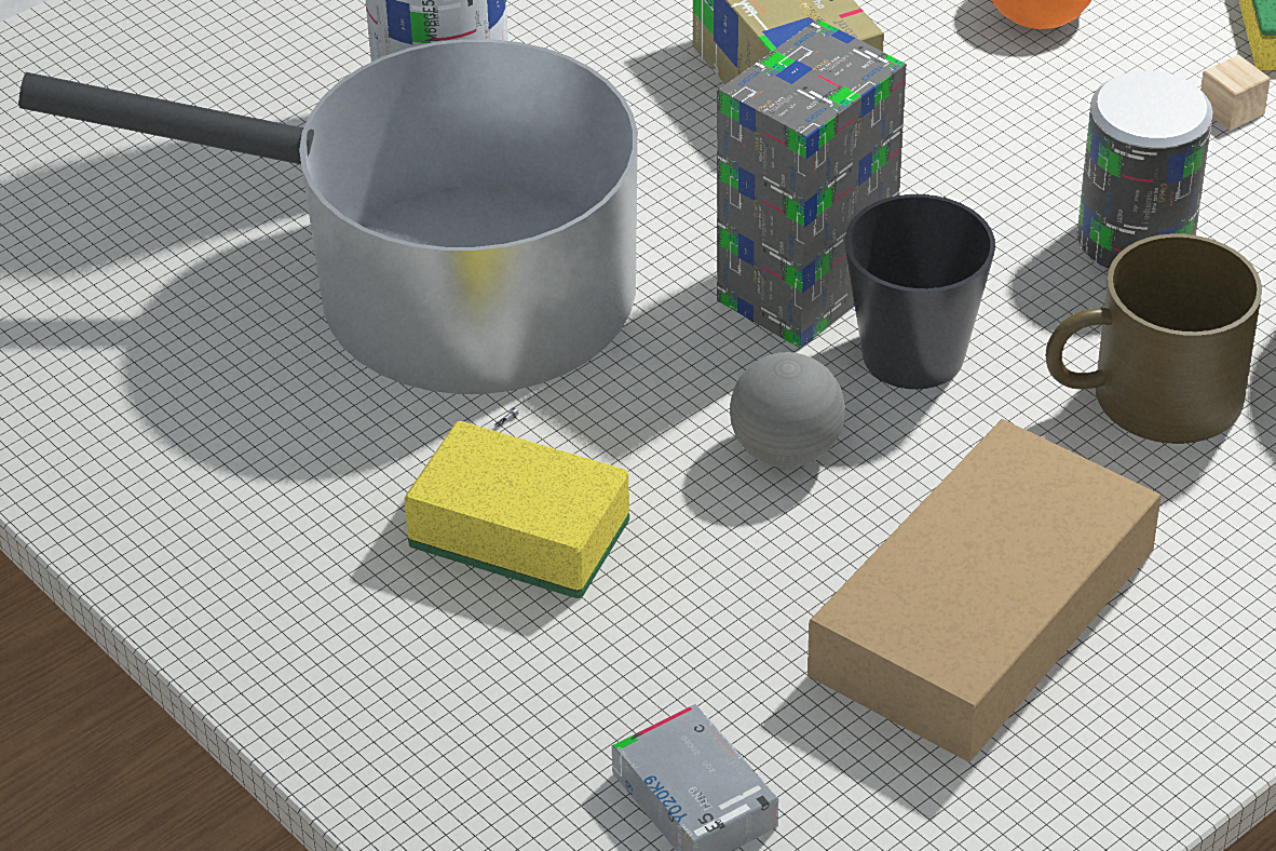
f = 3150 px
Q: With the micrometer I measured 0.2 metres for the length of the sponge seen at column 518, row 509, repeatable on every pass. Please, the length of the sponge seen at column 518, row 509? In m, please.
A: 0.2 metres
